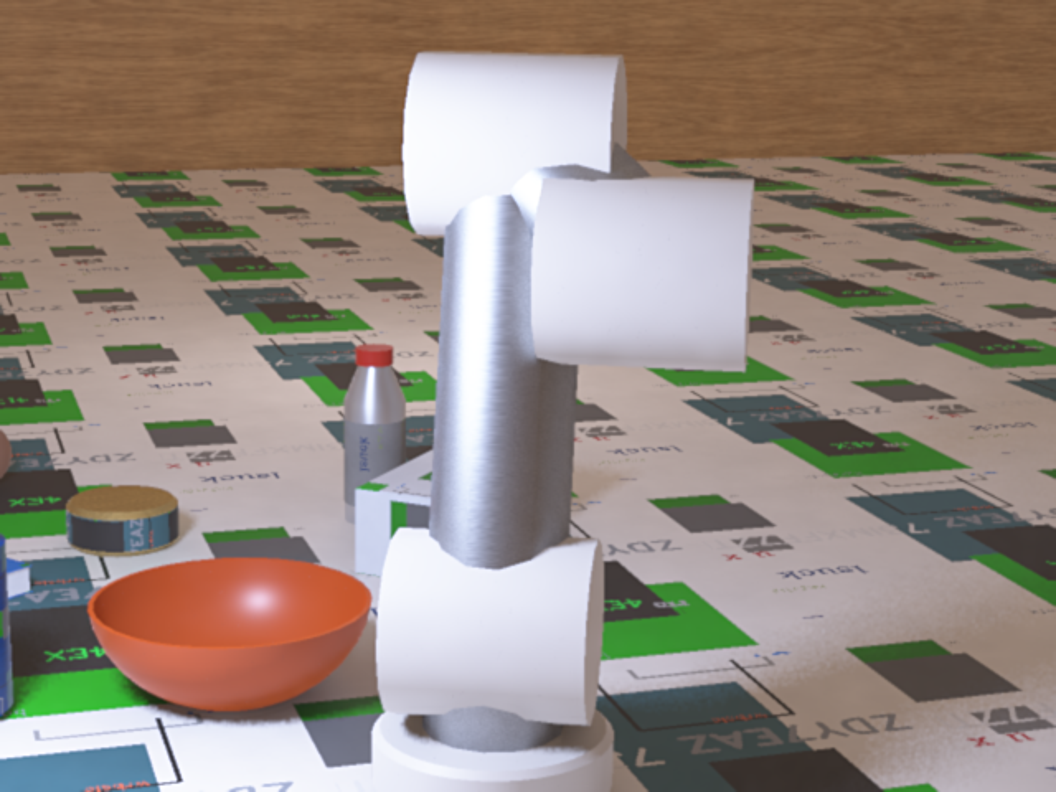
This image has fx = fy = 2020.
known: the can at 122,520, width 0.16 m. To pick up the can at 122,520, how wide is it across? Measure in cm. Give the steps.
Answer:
True span: about 16.0 cm, as given
No estimate is needed, so the answer is 16.0 cm.
